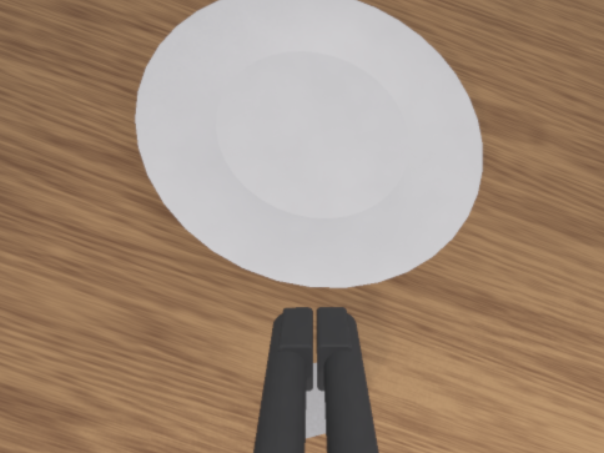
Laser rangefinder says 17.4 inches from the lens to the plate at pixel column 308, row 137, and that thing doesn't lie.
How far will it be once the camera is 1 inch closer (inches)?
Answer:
Going by the figure you gave, it's 16.4 inches.
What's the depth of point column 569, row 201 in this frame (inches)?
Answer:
The camera is 18.5 inches from point column 569, row 201.
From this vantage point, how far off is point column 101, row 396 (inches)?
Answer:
It's 13.4 inches away.
